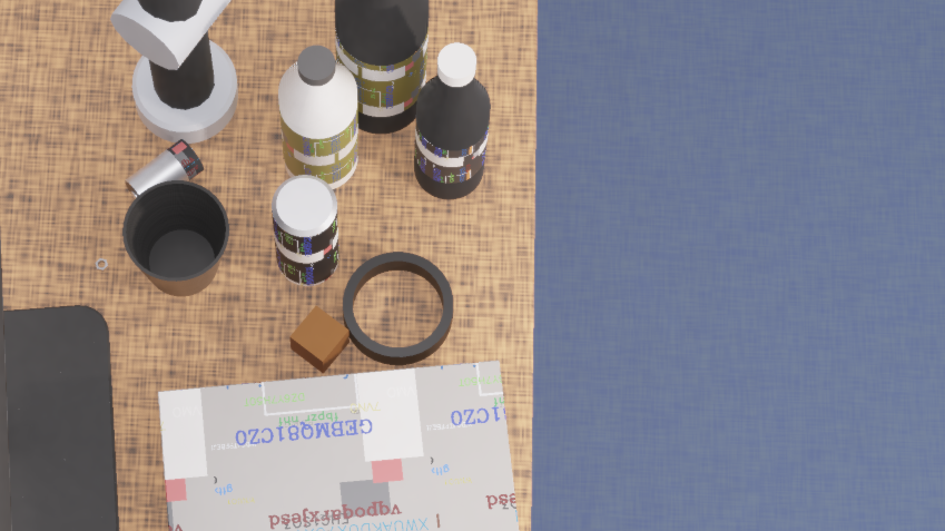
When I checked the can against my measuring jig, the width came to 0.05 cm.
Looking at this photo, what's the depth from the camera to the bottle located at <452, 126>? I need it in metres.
Approximately 2.23 meters.
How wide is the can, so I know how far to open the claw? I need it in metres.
That 0.05 cm doesn't fit this picture. I'd estimate 0.05 meters.
